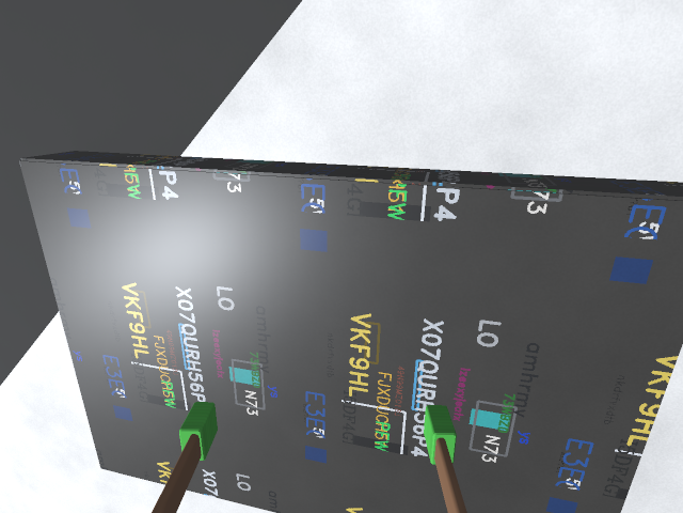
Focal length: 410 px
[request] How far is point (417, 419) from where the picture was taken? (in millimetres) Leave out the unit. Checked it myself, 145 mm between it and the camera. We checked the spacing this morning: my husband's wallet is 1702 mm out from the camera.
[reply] 145
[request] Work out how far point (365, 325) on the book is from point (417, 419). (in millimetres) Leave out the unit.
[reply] 40
